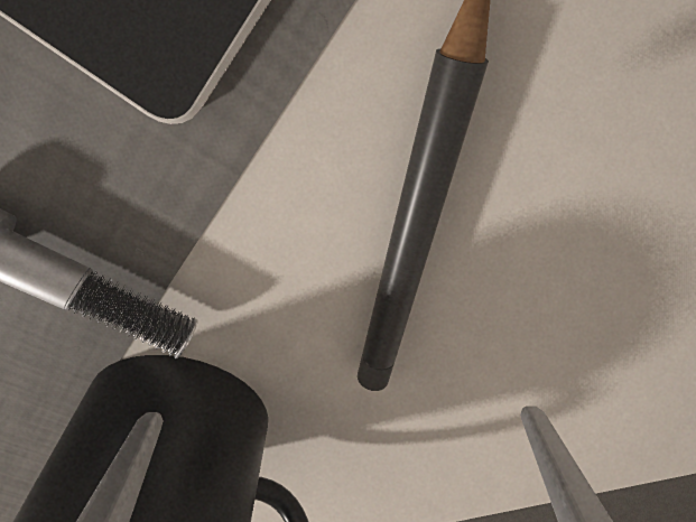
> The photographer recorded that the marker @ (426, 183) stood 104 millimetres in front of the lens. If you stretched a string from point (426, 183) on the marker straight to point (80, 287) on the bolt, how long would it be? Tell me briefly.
It comes to 92 millimetres.
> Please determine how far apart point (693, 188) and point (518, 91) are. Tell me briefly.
It comes to 54 millimetres.
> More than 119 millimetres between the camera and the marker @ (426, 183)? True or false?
False
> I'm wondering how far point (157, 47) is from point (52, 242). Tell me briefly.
I get 69 millimetres.
